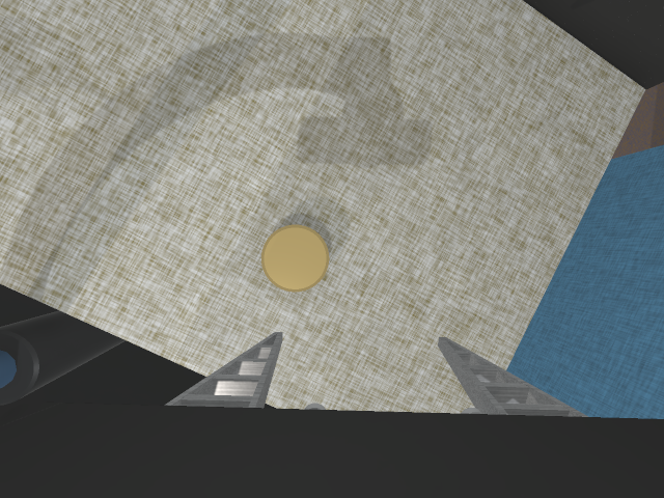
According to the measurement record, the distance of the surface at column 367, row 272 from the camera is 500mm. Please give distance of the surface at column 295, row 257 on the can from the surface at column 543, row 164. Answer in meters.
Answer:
0.545 m
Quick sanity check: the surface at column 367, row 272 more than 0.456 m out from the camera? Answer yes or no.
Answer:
yes
